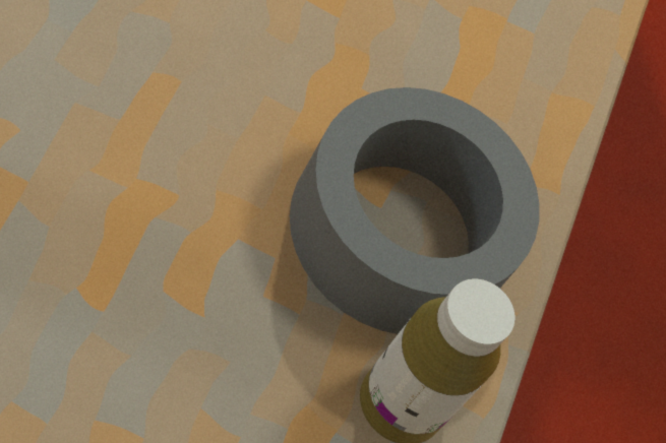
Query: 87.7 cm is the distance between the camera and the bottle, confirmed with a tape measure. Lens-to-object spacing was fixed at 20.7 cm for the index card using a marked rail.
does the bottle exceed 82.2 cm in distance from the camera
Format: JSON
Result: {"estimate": true}
